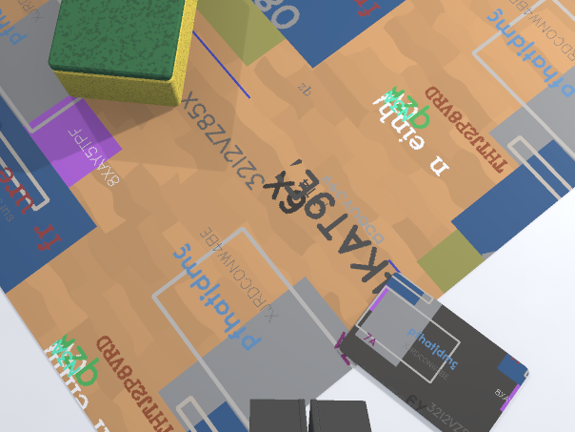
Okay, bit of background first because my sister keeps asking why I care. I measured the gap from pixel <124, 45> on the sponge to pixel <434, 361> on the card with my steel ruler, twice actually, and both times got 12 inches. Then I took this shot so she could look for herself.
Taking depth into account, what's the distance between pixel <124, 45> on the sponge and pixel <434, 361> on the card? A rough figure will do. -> In the real scene, pixel <124, 45> on the sponge and pixel <434, 361> on the card are separated by 12 inches, point to point.
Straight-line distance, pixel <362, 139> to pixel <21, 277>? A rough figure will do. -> A straight line from pixel <362, 139> to pixel <21, 277> would be 11 inches long.
